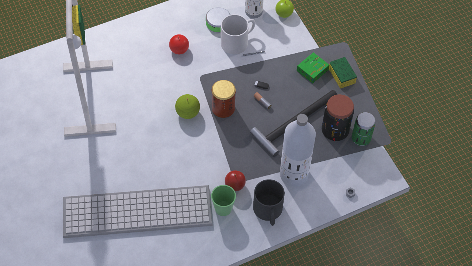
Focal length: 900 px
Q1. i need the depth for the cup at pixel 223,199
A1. Roughly 266 centimetres.

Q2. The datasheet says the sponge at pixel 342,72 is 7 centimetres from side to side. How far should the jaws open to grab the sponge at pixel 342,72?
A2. 7 centimetres.

